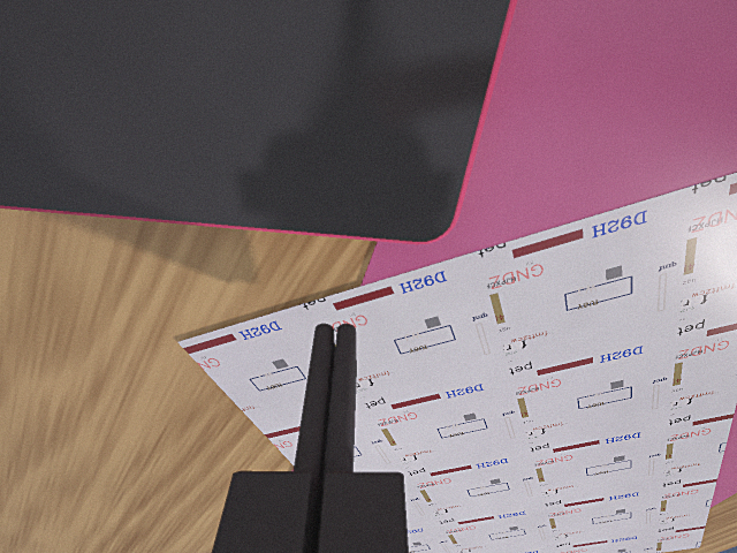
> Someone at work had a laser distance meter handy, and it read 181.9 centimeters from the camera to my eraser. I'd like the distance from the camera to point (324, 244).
~13.7 centimeters
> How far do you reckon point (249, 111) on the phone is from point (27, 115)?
~5.5 centimeters
